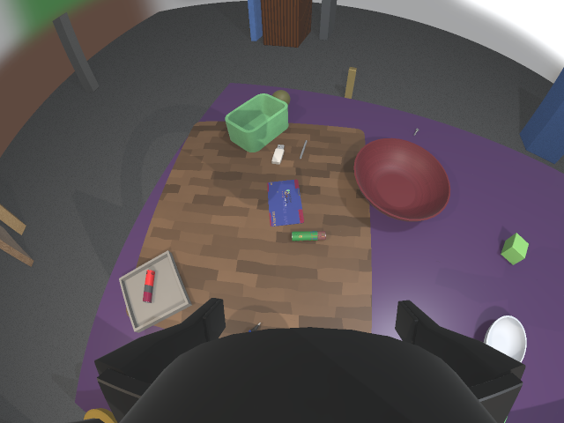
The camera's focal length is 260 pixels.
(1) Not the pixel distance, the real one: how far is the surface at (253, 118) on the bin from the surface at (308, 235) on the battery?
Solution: They're about 11.8 inches apart.
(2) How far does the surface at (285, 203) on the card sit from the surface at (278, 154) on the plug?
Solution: 4.1 inches
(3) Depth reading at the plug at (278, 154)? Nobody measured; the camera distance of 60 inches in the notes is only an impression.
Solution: Maybe 18.4 inches.
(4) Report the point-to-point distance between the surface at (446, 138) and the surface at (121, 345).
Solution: About 29.9 inches.
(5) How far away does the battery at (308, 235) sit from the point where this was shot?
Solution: Roughly 14.8 inches from the viewpoint.
